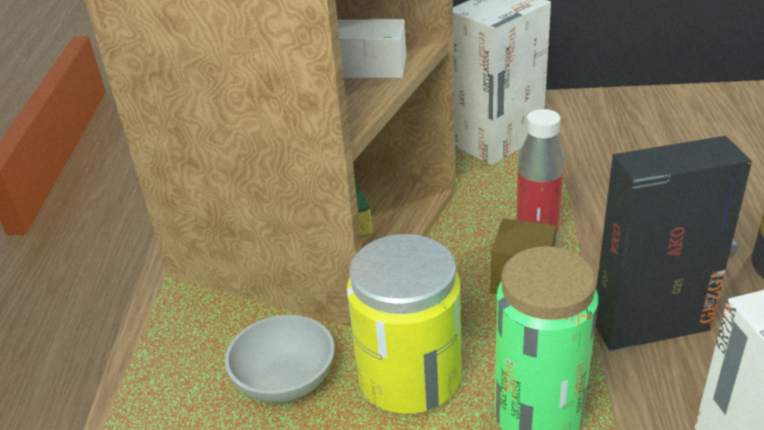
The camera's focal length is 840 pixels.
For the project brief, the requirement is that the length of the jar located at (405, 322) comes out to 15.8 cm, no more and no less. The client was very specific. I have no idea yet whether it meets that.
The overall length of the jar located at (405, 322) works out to 14.3 cm.
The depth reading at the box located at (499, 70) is 90 cm.
